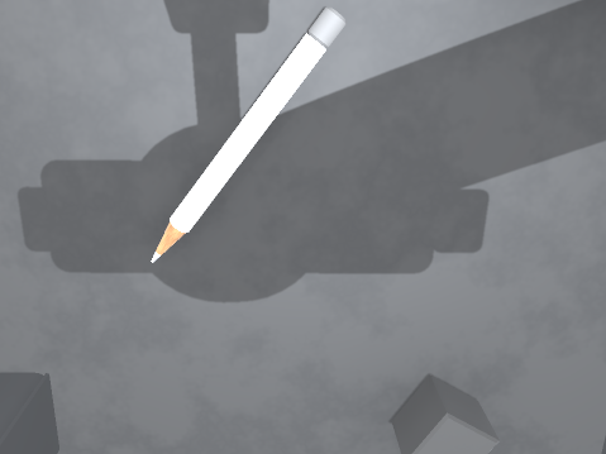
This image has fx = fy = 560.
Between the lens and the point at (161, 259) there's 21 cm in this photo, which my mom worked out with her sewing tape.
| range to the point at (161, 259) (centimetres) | 21 |
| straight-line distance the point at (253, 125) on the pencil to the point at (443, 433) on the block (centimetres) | 13.3 |
